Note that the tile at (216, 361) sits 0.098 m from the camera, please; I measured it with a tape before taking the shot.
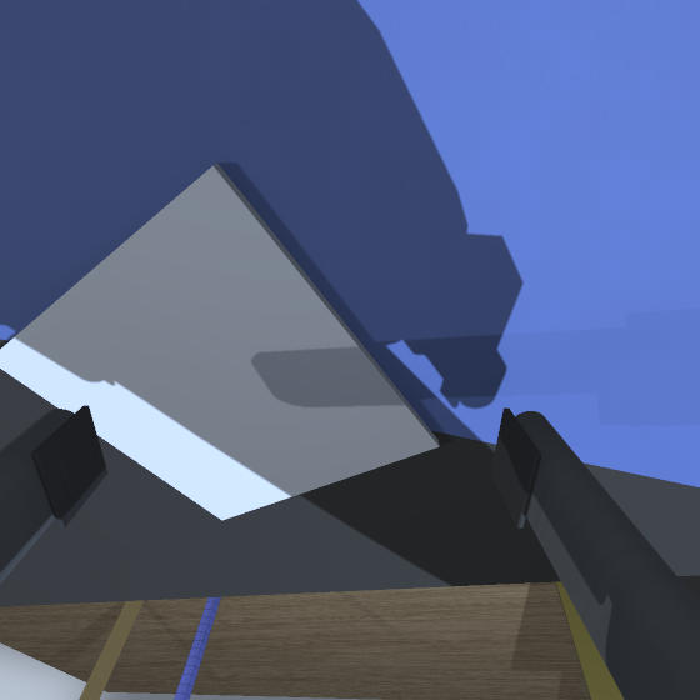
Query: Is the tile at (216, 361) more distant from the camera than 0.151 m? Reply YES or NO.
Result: NO
